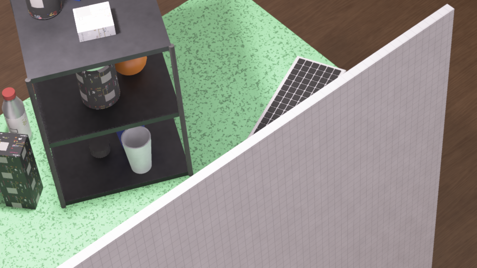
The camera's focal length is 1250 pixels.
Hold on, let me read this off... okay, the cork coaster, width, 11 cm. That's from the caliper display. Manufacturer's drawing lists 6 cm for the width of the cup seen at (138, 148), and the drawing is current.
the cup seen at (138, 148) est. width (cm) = 6
